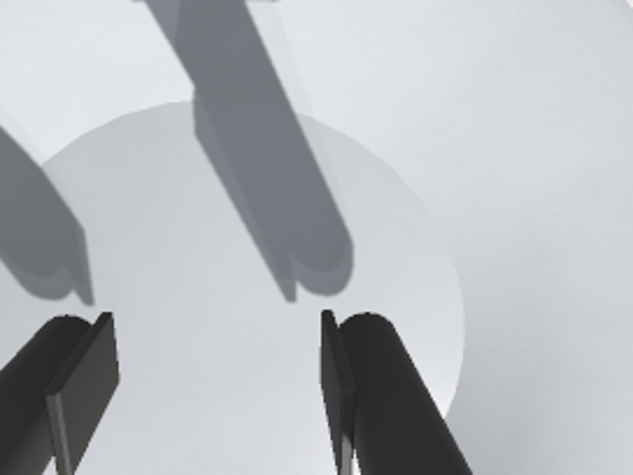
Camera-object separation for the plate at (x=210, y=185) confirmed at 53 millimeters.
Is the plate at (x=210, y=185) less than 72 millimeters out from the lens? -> yes
